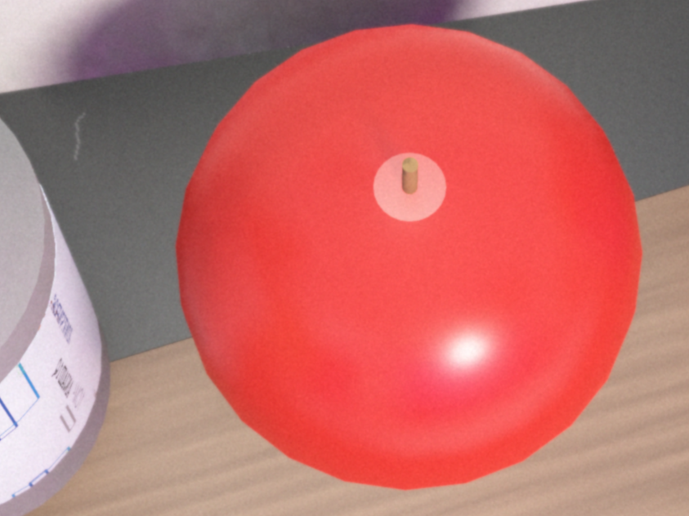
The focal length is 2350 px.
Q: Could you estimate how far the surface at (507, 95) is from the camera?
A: ~38 cm
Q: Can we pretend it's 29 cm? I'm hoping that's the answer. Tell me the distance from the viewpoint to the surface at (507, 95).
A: ~38 cm
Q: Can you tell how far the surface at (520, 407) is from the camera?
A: ~37.7 cm
